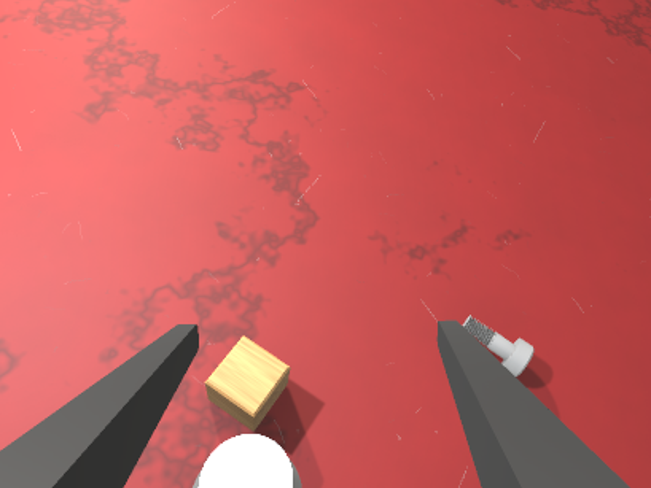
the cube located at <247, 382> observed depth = 29.5cm.
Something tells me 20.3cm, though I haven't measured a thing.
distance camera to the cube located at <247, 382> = 29.5cm.
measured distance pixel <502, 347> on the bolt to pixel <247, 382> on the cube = 16cm.
